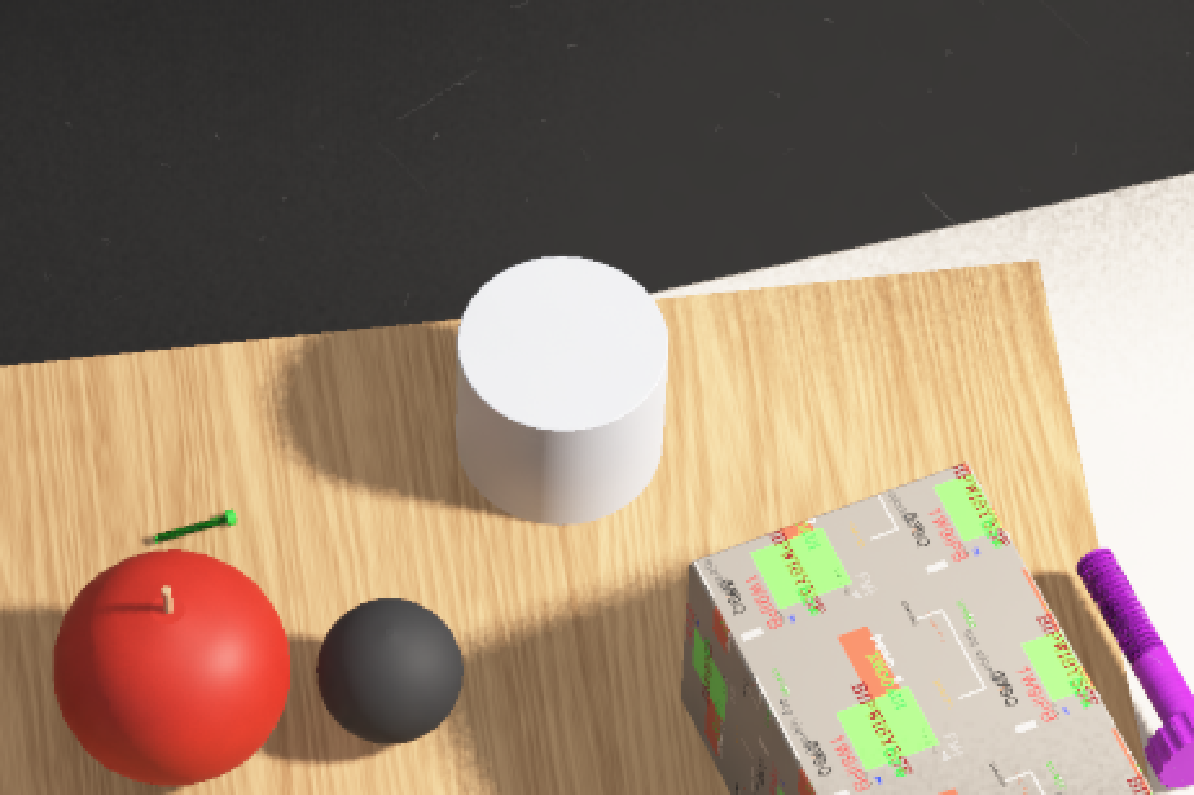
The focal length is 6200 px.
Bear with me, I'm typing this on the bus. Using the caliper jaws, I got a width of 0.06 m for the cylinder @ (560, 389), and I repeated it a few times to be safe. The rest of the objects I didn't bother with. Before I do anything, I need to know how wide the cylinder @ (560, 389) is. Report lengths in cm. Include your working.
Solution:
Real size = 6.0 cm (from the question)
So the width is 6.0 cm.
